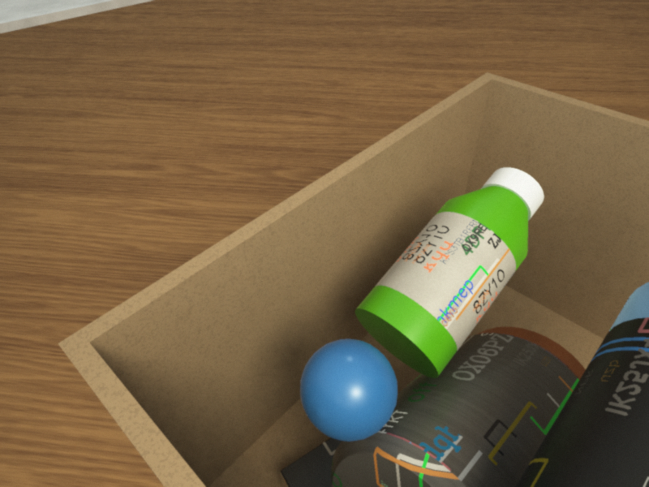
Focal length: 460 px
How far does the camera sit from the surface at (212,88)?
Around 695 mm
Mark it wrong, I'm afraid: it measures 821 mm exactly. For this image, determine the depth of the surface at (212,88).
821 mm
